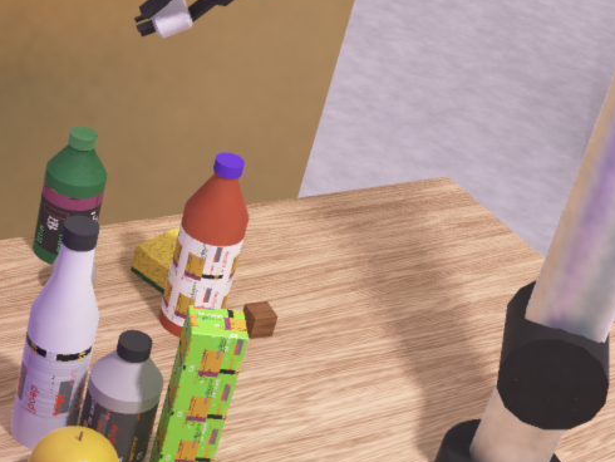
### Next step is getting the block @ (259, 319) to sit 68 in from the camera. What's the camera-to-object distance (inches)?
roughly 54.5 in

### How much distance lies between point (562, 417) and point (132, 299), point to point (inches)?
roughly 19.5 in

